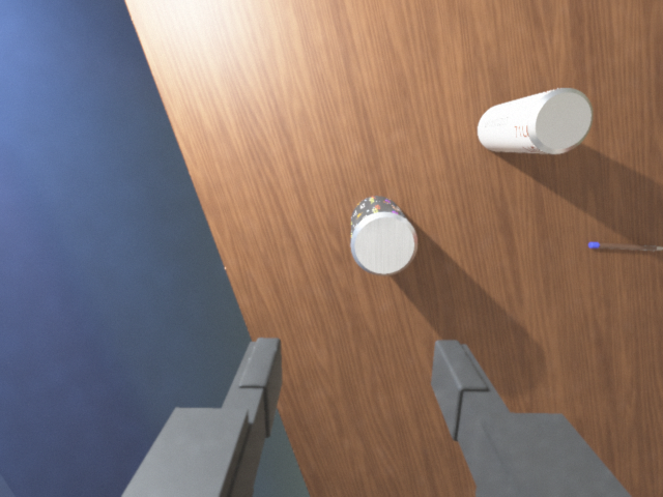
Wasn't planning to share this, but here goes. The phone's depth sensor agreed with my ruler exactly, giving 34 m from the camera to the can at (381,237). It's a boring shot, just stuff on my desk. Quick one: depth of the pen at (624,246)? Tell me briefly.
It's about 45 cm away.
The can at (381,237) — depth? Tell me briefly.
That 34 m doesn't fit this picture. I'd estimate 34 cm.
